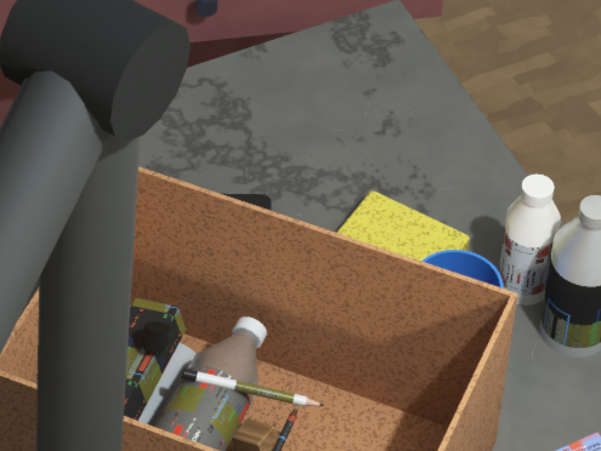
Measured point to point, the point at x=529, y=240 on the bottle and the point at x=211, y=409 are 0.36m apart.
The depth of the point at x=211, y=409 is 2.07m.
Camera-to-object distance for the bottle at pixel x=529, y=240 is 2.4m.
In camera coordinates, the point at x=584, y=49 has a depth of 4.01m.
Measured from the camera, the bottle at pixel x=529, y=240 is 2.4m away.
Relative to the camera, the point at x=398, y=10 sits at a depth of 2.77m.
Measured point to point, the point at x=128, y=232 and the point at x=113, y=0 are 0.2m apart.
